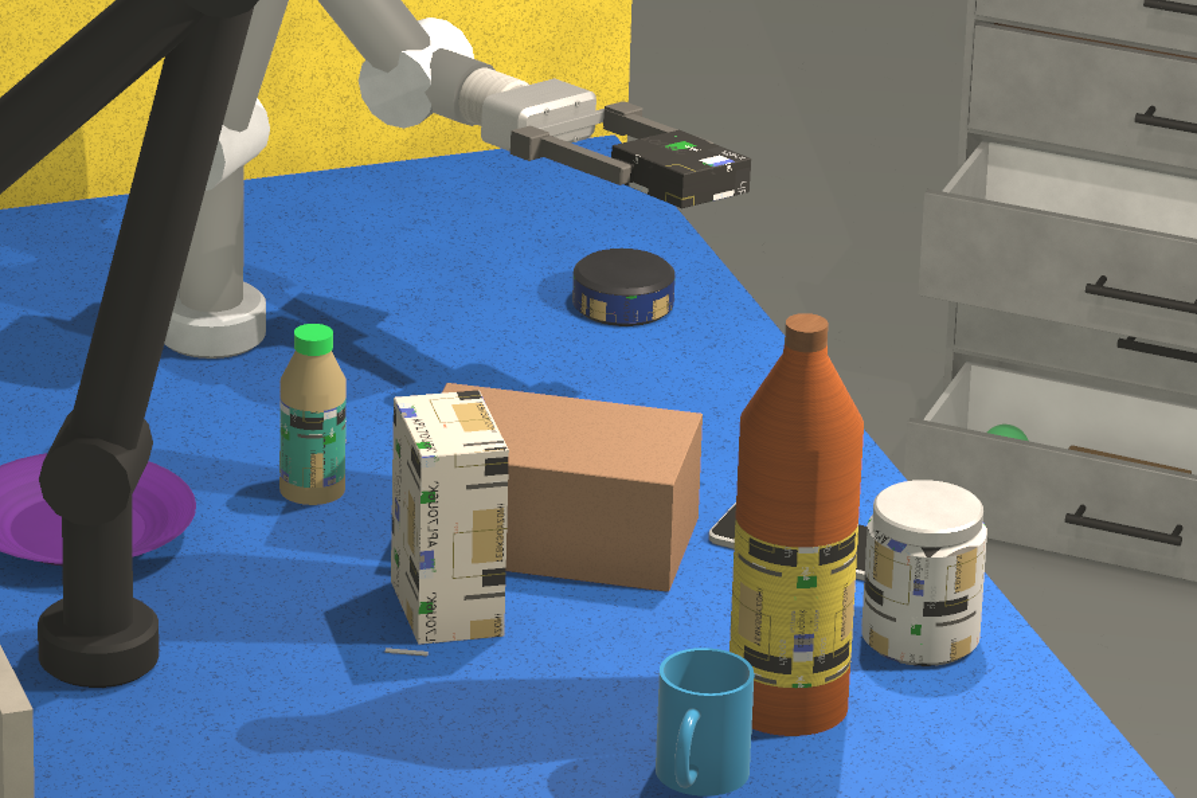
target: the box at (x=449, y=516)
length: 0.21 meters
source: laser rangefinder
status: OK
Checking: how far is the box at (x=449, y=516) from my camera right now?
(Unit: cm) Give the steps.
True size = 21.0 cm, as given
Opposite edges: (447, 641), (451, 393)
Size in the image = √((451 − 447)² + (641 − 393)²) = 248 px
Focal length ≈ 5460 px
Depth = focal length × true size / size in the image = 5460 × 21.0 / 248 = 462.3 cm
